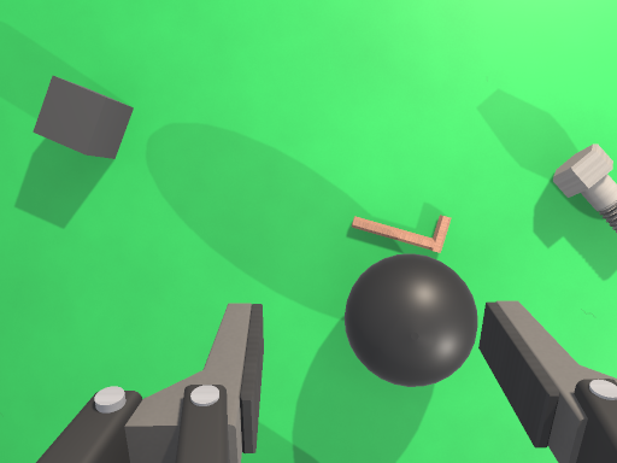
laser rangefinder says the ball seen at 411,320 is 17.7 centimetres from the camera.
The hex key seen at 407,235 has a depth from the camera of 22 centimetres.
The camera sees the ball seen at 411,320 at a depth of 17.7 centimetres.
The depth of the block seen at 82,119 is 21.2 centimetres.
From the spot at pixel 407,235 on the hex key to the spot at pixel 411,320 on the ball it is 5.2 centimetres.
